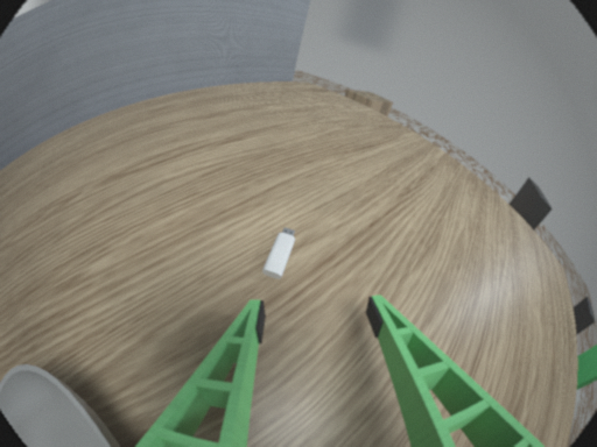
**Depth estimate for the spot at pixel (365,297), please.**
0.128m

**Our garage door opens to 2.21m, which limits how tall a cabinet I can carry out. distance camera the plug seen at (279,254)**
0.131m

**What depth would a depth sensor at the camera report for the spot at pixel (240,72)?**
0.49m

